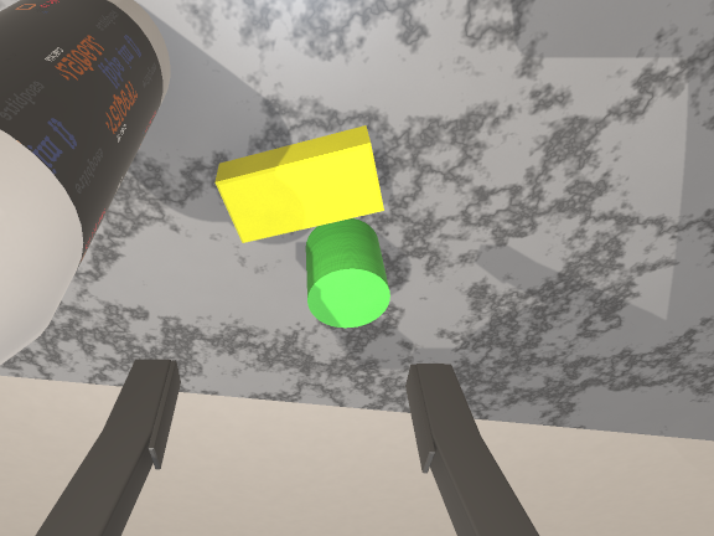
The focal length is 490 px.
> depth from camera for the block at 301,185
About 20.2cm.
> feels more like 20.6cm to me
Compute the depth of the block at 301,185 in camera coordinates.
About 20.2cm.
